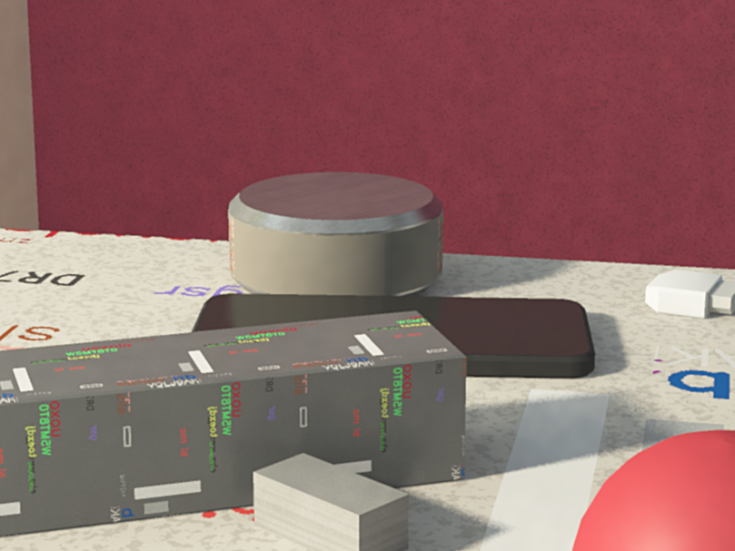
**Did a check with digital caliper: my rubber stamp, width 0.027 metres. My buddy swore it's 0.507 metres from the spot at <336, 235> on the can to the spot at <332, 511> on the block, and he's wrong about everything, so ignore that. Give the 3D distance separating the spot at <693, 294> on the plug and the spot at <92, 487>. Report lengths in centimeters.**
27.1 centimetres

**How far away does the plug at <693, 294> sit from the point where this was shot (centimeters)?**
67.8 centimetres

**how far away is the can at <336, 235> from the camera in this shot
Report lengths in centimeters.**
67.9 centimetres

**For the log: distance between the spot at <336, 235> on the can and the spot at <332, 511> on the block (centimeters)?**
21.4 centimetres

